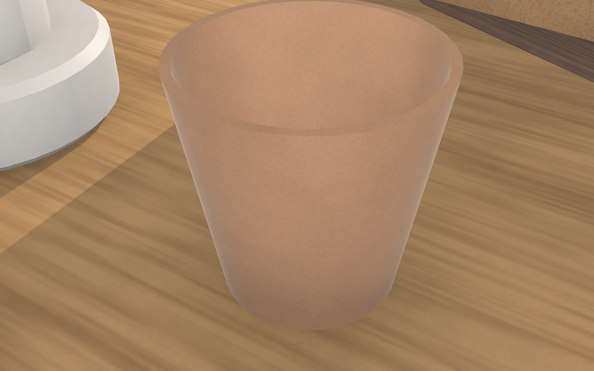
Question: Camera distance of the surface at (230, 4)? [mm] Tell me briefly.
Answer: Looks like 410 millimetres.

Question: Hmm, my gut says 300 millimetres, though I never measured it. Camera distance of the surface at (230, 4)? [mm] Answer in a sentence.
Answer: The surface at (230, 4) sits about 410 millimetres away.

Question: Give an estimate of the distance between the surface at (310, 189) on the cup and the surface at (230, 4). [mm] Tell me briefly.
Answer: Roughly 270 millimetres in a straight line.

